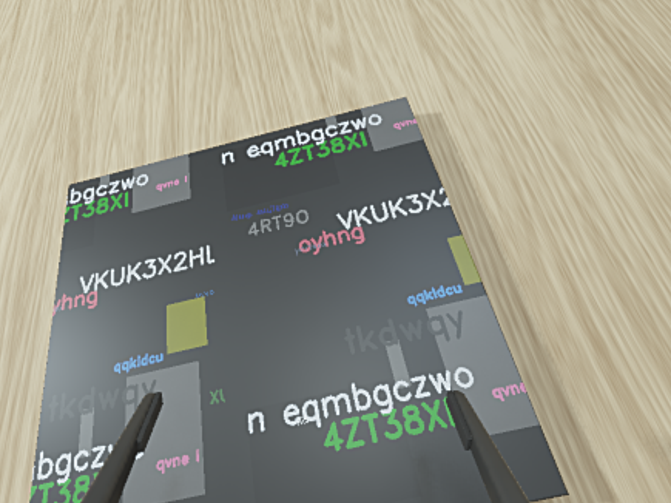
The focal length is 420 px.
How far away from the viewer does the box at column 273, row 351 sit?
Roughly 9 in.

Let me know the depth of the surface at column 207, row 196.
Roughly 10.7 in.

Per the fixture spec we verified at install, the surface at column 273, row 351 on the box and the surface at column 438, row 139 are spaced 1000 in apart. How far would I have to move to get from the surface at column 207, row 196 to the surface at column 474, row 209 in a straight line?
Roughly 6.7 in.

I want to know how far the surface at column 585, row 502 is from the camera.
Roughly 8.3 in.

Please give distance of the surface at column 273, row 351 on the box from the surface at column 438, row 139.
Roughly 7 in. The 1000 in figure must have the wrong number or unit.

